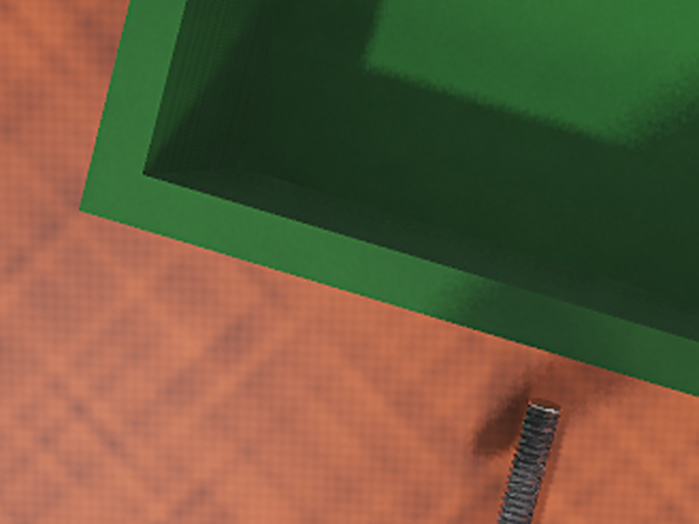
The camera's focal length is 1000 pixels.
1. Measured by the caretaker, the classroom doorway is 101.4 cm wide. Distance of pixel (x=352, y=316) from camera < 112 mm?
Nope.
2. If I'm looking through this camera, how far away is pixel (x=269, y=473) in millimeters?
175 mm.
